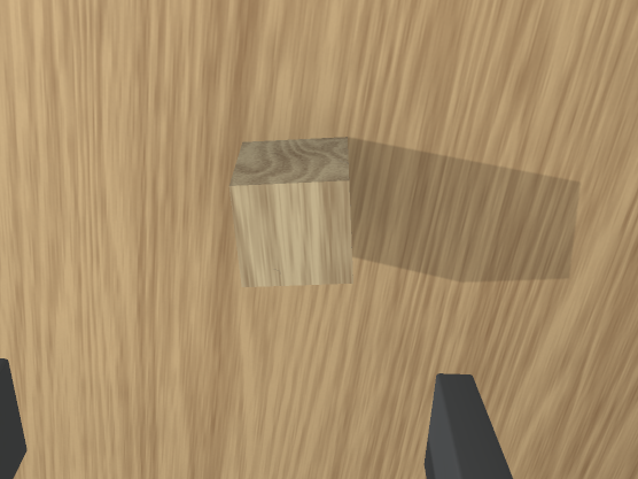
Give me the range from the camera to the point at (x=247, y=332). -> 21.1 centimetres
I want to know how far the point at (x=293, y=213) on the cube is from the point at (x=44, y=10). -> 7.6 centimetres
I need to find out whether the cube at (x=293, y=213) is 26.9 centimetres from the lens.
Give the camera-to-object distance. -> 16.2 centimetres
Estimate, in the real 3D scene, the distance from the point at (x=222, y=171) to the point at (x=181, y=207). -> 1.5 centimetres
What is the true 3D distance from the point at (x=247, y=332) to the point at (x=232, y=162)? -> 5.3 centimetres
